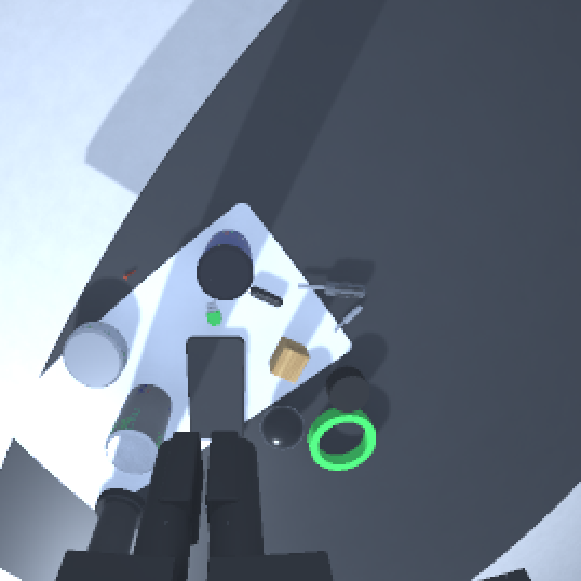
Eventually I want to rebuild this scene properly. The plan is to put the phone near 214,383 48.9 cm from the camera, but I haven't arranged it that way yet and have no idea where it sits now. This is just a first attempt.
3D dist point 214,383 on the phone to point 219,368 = 2.3 cm
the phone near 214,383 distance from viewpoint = 53.2 cm
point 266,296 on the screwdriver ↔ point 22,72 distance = 115.4 cm
